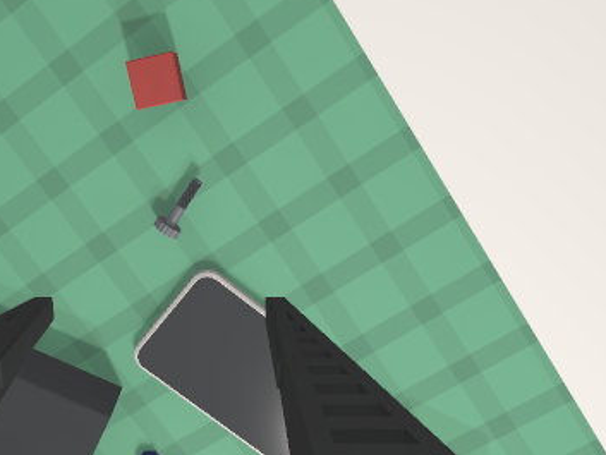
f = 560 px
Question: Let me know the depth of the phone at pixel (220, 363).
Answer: The phone at pixel (220, 363) is at a depth of 311 mm.

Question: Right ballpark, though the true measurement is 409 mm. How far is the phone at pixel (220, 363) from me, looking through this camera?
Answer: The distance from the camera to the phone at pixel (220, 363) is 409 mm.

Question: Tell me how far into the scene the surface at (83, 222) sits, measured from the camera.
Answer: The distance between the lens and the surface at (83, 222) is 384 mm.

